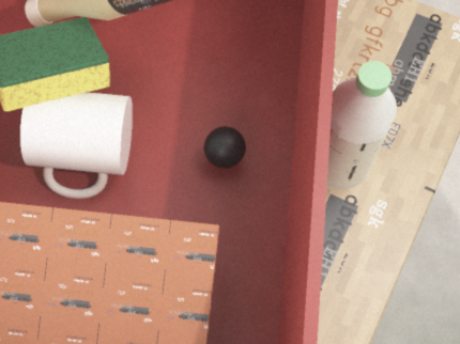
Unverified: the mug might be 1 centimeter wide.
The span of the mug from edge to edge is 11.1 centimeters.
